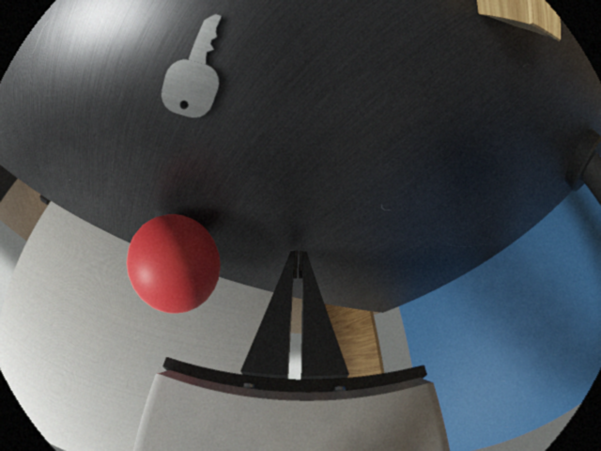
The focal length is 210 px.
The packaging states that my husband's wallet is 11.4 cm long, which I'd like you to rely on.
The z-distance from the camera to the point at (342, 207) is 11.9 cm.
